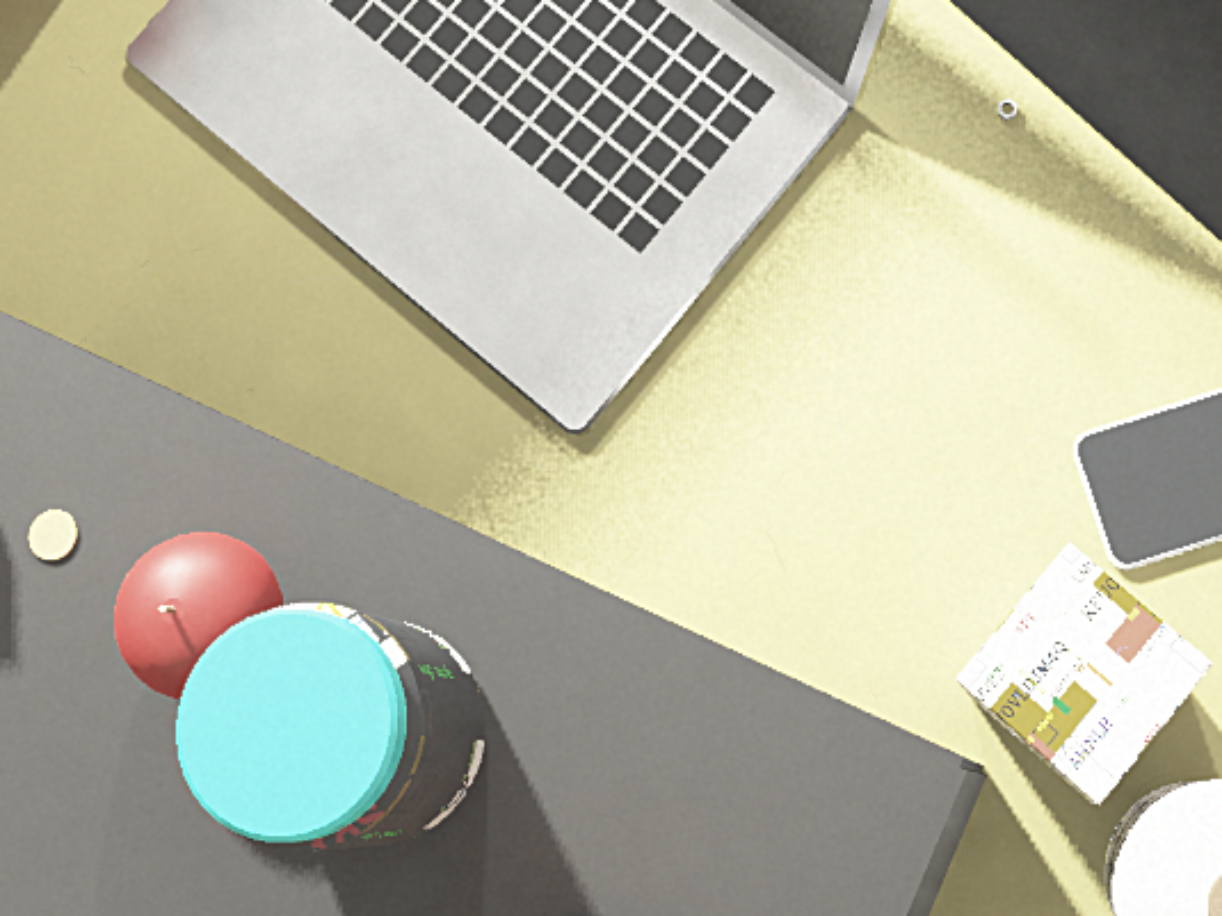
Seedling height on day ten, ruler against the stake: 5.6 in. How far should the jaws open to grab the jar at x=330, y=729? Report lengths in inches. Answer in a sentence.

Measured across, the jar at x=330, y=729 comes to 3 in.

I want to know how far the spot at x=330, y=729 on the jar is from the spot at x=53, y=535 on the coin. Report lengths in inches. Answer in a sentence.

The 3D distance between the spot at x=330, y=729 on the jar and the spot at x=53, y=535 on the coin comes to 8 in.

